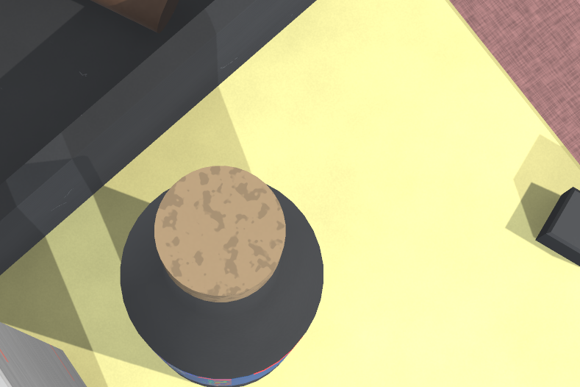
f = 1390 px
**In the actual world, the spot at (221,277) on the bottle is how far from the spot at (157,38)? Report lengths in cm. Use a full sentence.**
Measured point to point, the spot at (221,277) on the bottle and the spot at (157,38) are 25.9 cm apart.

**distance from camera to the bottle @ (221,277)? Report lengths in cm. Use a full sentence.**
The camera sees the bottle @ (221,277) at a depth of 31.4 cm.

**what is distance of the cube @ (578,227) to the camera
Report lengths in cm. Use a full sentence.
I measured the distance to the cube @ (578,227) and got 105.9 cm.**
Relative to the camera, the cube @ (578,227) sits at a depth of 105.9 cm.

